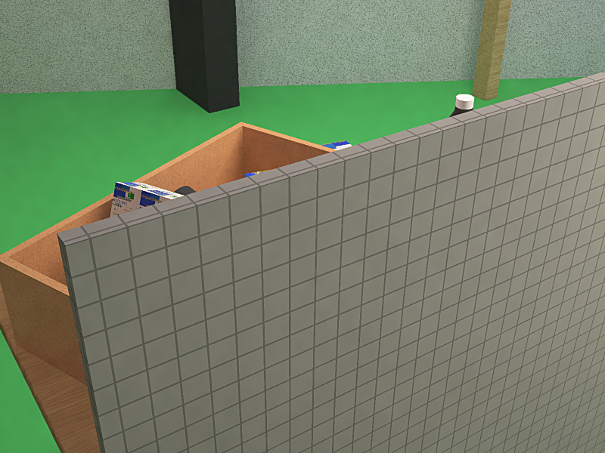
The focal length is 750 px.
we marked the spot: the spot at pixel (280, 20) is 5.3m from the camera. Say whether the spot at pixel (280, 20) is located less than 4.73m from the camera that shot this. nope
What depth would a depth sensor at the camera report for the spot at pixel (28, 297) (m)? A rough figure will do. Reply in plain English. 1.32m from the camera.
